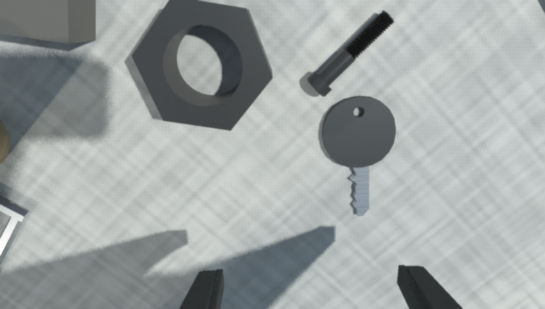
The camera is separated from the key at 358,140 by 15 cm.
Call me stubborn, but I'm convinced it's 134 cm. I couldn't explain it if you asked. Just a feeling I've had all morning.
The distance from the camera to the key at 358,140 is 15 cm.
